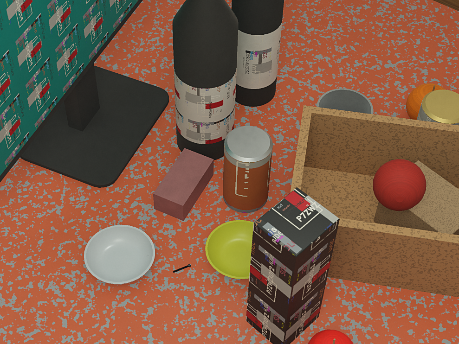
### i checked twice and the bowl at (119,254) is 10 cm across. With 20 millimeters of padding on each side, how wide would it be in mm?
140 millimeters

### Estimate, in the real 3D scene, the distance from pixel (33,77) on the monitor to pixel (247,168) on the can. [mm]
~317 millimeters

